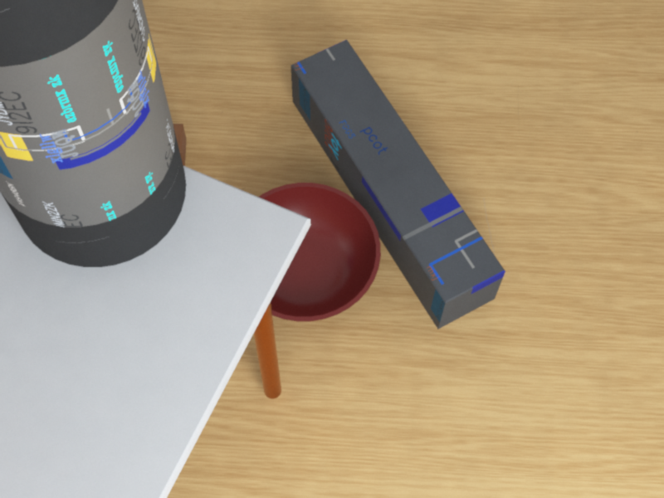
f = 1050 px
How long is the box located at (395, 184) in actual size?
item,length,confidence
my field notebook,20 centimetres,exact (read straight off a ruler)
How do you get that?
Depth ≈ 67.8 cm
Opposite edges: (314, 54), (476, 308)
Size in pixels = √((476 − 314)² + (308 − 54)²) = 301 px
Real size = depth × size in pixels / focal length = 67.8 × 301 / 1050 = 19.4 cm
